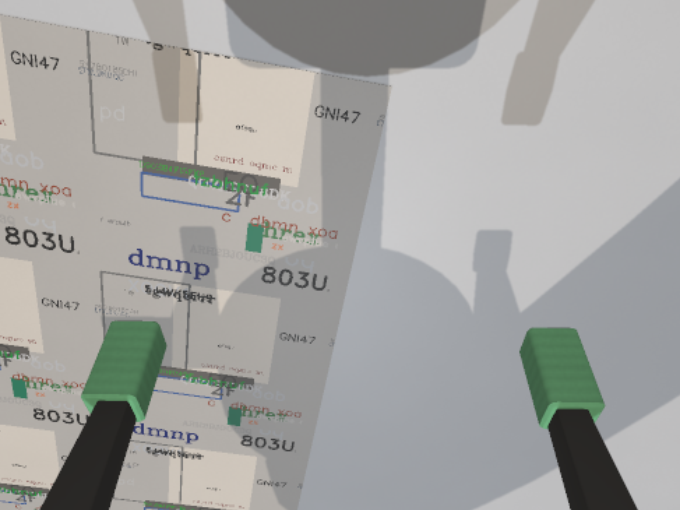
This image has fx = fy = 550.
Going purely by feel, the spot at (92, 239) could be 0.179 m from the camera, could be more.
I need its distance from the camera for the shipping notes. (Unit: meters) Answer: Roughly 0.143 m from the viewpoint.
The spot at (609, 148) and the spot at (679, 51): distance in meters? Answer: Estimated: 0.024 m.
